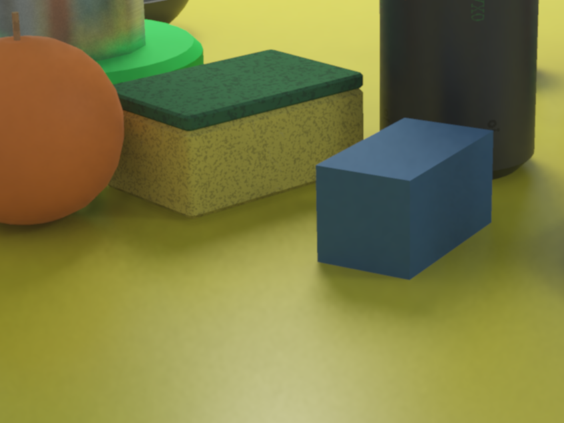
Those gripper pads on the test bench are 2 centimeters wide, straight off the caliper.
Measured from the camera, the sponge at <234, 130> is 63 centimeters away.
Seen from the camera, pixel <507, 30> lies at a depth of 64 centimeters.
